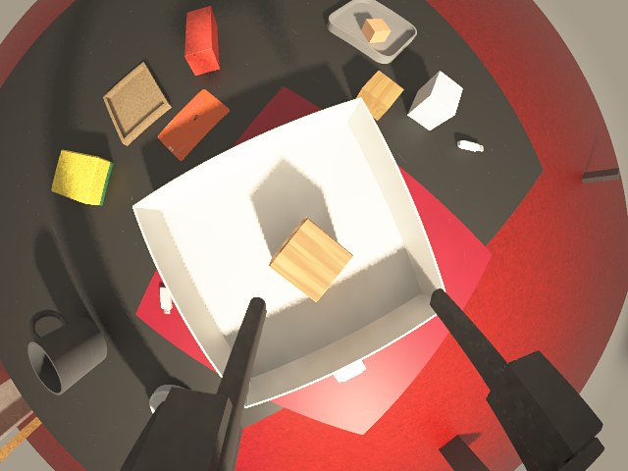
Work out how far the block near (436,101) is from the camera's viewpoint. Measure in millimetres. 232mm.
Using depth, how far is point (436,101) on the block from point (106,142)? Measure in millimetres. 430mm.
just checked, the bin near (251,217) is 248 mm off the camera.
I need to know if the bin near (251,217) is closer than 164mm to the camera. Nope.
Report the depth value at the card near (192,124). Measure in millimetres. 238mm.
